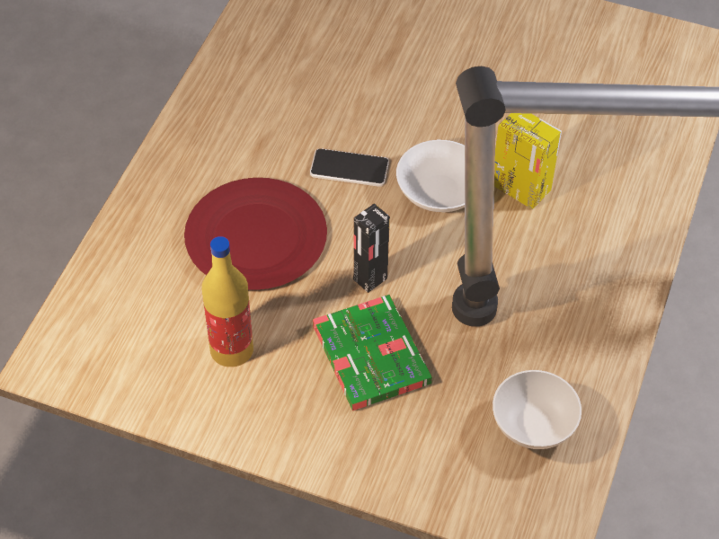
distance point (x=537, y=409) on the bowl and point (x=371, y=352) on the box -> 1 foot
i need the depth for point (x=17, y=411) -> 10.7 feet
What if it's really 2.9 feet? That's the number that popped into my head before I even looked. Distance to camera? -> 10.7 feet
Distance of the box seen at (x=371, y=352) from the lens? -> 8.3 feet
